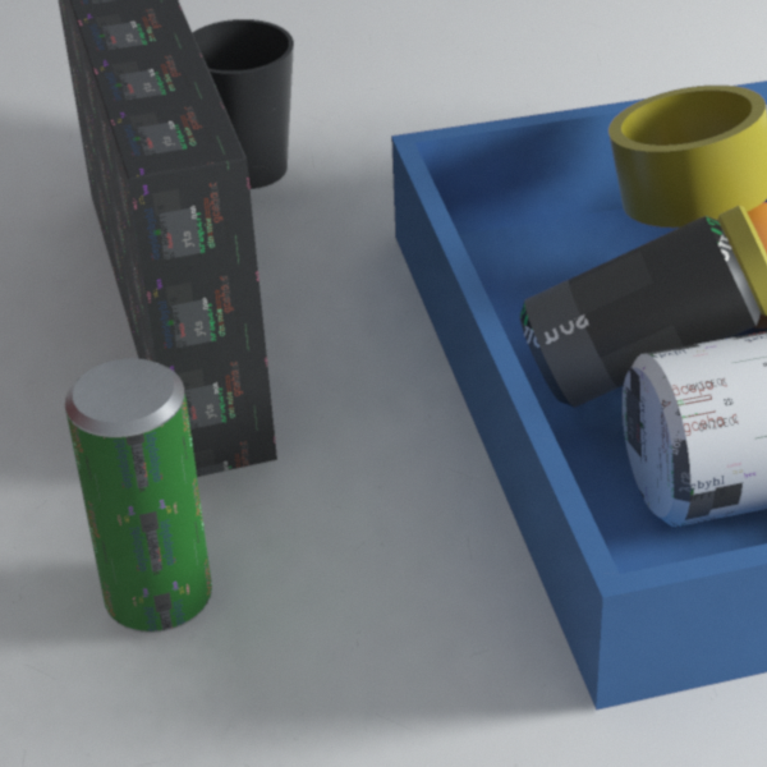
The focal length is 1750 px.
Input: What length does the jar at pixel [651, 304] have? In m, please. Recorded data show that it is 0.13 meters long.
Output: Based on your figure, 0.13 meters.
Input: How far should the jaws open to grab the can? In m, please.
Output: 0.052 meters wide.
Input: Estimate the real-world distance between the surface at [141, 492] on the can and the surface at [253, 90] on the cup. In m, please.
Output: Straight line: 0.386 meters.
